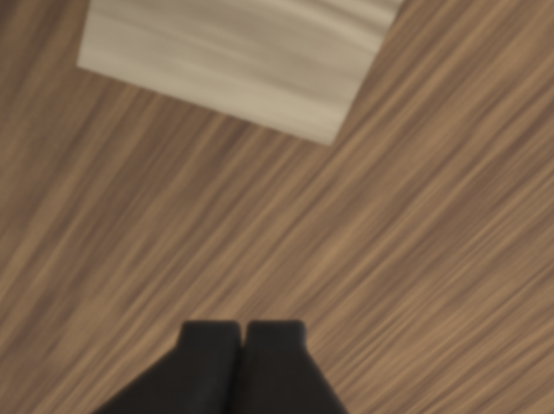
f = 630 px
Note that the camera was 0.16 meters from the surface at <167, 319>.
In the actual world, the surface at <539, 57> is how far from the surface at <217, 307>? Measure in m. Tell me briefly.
Straight line: 0.095 meters.
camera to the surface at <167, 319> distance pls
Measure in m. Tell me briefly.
I'll go with the given 0.16 meters.
